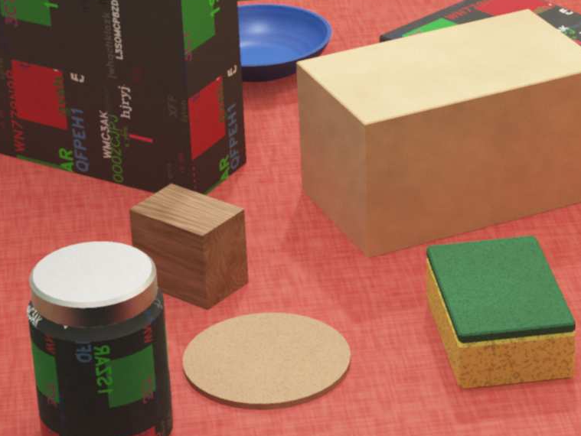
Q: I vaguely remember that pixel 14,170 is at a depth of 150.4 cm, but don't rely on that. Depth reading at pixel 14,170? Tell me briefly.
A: Approximately 143.2 cm.
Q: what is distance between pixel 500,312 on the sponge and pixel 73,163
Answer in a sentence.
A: It comes to 35.2 cm.
